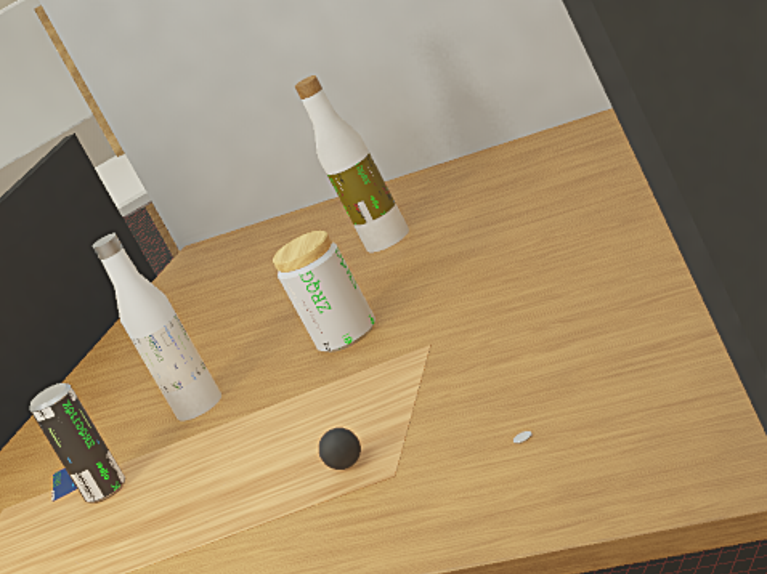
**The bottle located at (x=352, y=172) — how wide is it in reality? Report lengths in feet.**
0.2 ft

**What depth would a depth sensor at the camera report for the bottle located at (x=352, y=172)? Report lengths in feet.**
8.6 ft

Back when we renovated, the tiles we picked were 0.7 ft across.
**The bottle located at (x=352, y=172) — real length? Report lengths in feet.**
0.8 ft

